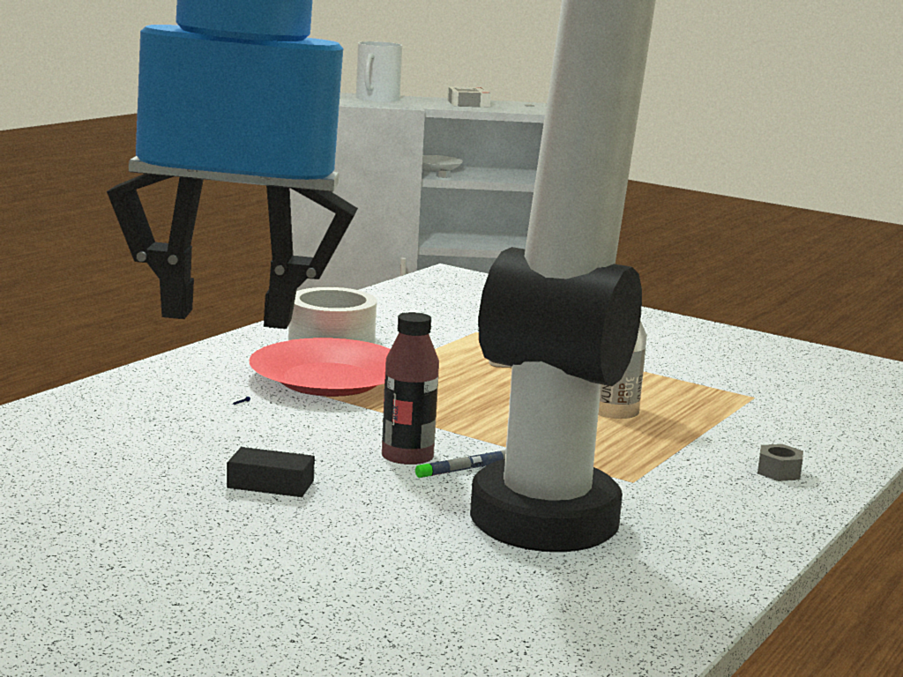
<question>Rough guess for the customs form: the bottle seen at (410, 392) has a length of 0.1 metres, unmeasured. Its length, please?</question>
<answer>0.14 metres</answer>
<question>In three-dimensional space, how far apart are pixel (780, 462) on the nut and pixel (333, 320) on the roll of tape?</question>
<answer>0.53 metres</answer>
